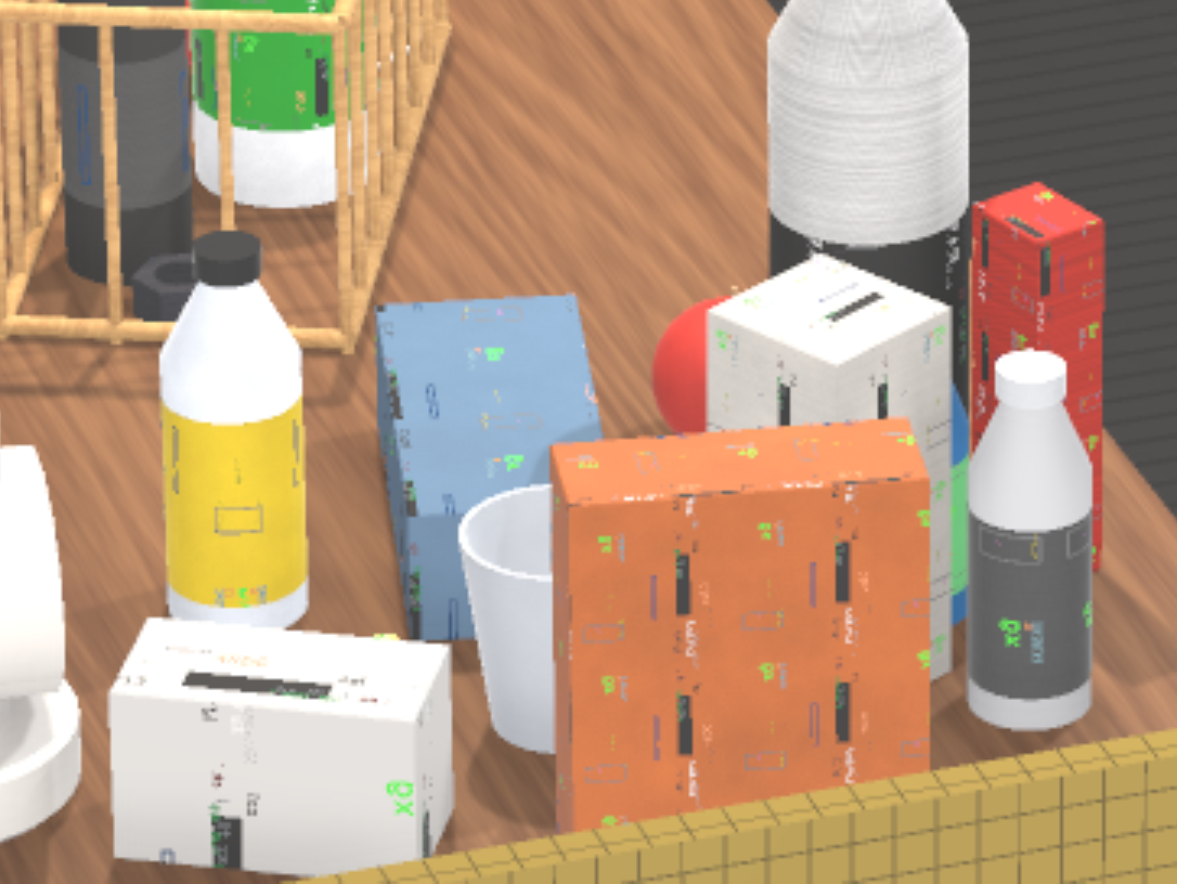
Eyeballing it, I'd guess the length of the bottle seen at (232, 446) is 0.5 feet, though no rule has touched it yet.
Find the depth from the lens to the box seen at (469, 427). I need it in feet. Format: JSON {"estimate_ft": 16.1}
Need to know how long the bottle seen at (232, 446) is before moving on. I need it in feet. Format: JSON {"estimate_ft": 0.6}
